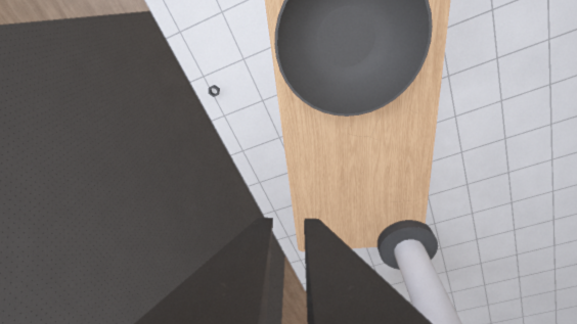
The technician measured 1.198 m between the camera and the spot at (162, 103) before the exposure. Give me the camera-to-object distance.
1.198 m
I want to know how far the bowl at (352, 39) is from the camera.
Approximately 0.466 m
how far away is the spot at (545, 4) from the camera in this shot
Approximately 0.443 m
